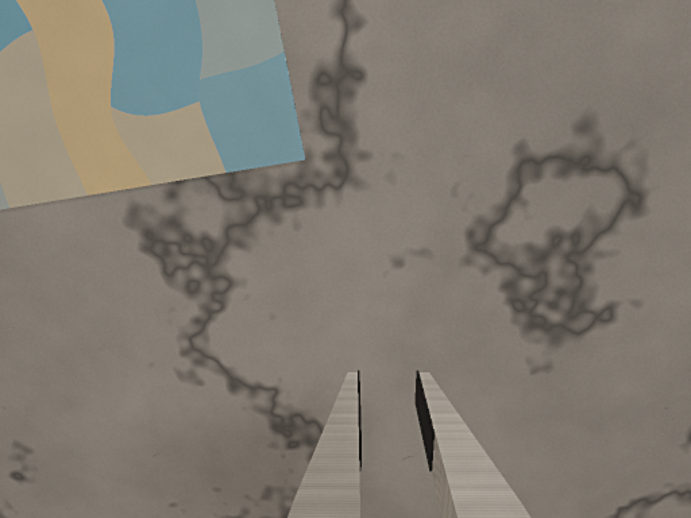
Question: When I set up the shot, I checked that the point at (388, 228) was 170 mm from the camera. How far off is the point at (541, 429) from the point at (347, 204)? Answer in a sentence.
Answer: From the point at (347, 204) to the point at (541, 429) it is 138 mm.

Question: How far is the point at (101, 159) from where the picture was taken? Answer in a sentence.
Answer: In camera coordinates, the point at (101, 159) has a depth of 164 mm.

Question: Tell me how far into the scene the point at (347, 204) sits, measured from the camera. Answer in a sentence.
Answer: The point at (347, 204) is at a depth of 167 mm.

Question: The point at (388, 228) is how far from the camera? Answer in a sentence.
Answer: The distance from the camera to the point at (388, 228) is 170 mm.

